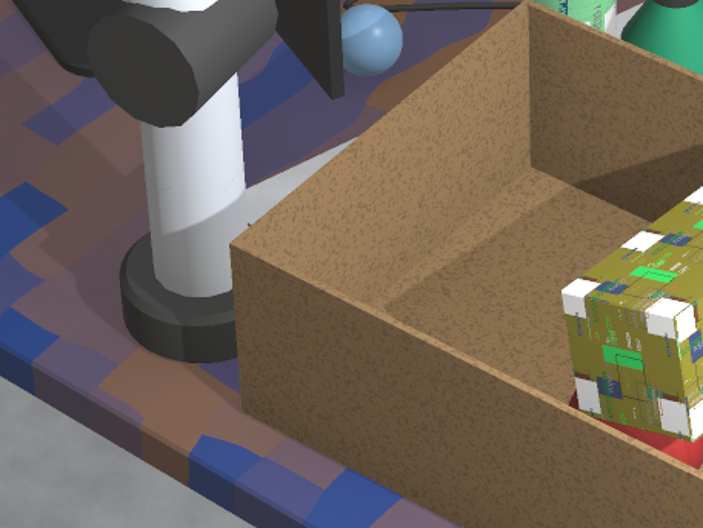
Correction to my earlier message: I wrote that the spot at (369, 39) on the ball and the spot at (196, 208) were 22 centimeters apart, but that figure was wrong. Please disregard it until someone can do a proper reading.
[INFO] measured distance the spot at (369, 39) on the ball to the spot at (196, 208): 25 centimeters.
